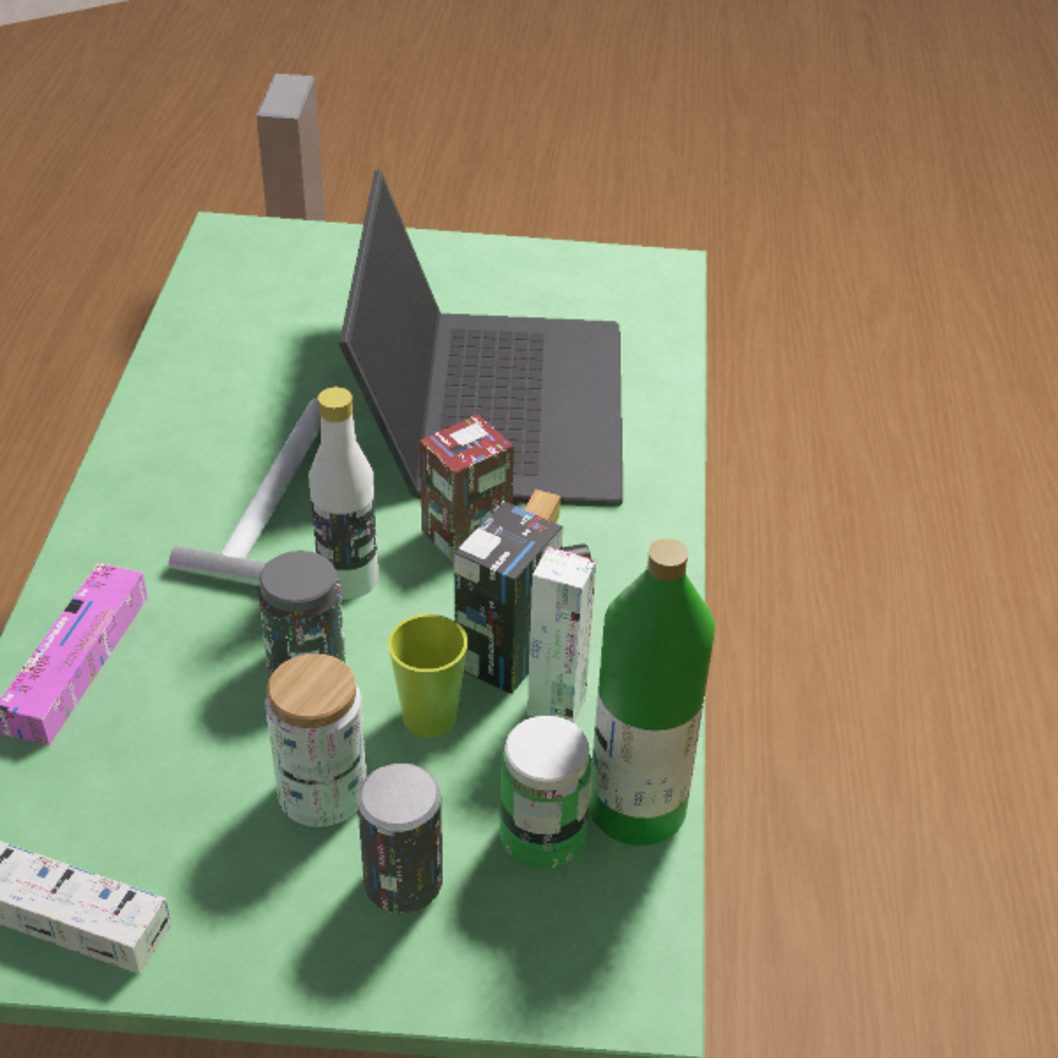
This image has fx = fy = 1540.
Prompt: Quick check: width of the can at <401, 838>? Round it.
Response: 6 centimeters

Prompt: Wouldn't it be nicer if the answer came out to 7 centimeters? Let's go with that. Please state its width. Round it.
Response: 6 centimeters

